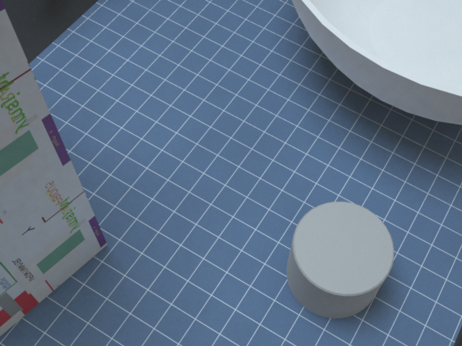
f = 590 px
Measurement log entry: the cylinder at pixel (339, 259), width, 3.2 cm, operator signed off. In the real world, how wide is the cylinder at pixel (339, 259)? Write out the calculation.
True size = 3.2 cm, as given
No estimate is needed, so the answer is 3.2 cm.
